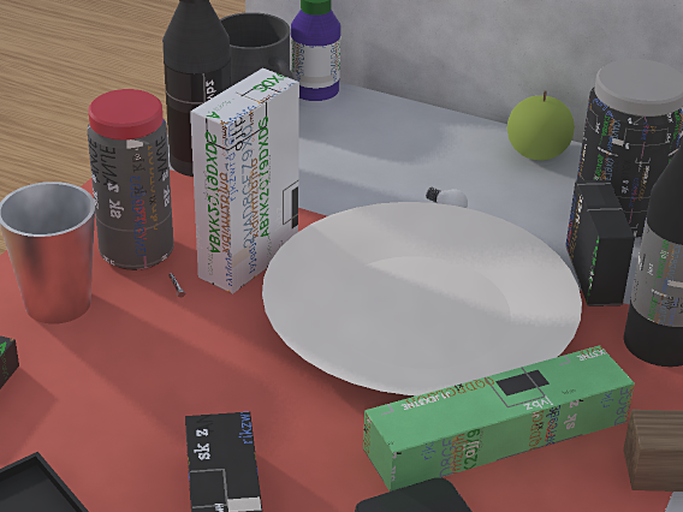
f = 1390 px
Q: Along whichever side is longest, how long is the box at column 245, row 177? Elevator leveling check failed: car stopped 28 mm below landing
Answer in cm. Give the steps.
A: Depth ≈ 112.9 cm
Opposite edges: (244, 79), (244, 284)
Apparent size = 284 - 79 = 205 px
True size = depth * apparent size / focal length = 112.9 * 205 / 1390 = 16.7 cm
